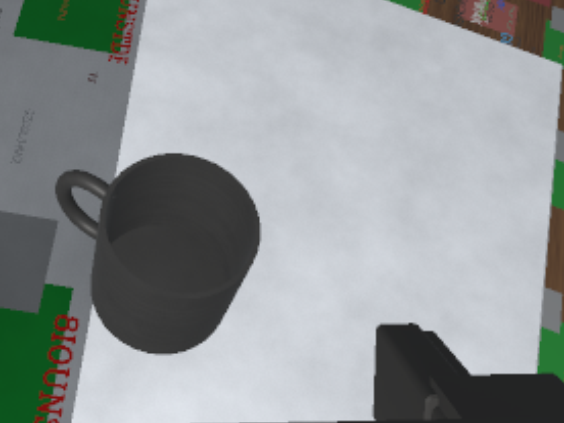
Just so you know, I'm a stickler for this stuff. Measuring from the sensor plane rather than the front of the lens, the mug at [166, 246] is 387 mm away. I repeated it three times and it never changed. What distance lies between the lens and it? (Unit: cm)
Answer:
38.7 centimeters.
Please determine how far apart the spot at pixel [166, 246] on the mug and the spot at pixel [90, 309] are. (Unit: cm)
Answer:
5.1 centimeters.
